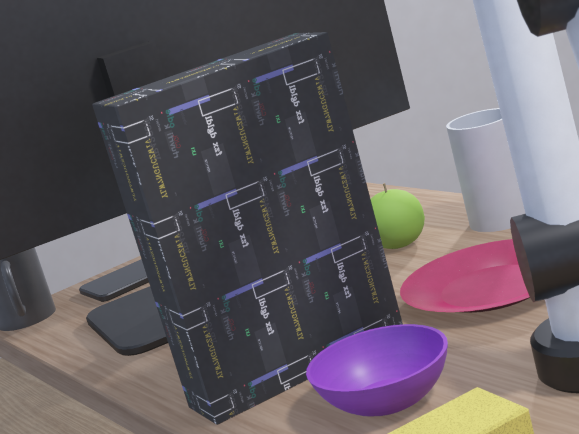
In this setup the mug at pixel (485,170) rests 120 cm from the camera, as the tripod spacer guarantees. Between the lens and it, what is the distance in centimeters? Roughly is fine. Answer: 120
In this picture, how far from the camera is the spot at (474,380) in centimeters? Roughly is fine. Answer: 91
